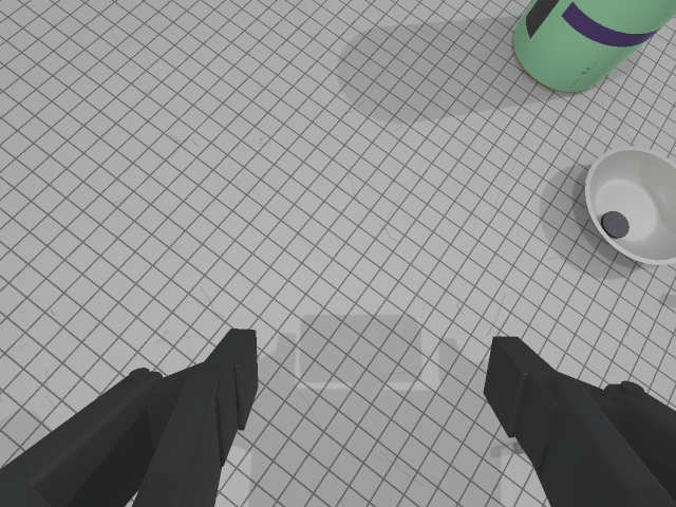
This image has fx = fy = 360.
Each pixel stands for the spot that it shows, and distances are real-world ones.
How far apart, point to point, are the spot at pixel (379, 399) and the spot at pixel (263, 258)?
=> 104 mm
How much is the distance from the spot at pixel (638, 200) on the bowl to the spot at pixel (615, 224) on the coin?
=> 31 mm
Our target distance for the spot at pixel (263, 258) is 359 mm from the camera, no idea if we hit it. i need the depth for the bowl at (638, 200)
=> 243 mm
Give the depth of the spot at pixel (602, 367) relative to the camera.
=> 218 mm
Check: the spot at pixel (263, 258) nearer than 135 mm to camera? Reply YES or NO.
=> NO
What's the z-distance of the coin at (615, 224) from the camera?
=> 233 mm
